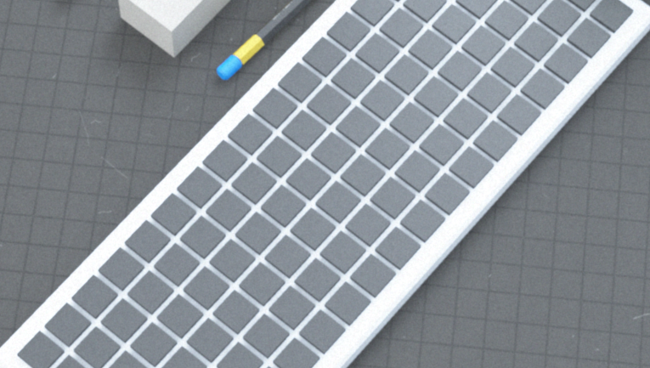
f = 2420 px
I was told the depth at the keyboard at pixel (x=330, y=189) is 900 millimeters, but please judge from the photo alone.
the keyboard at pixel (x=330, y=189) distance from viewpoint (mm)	1184
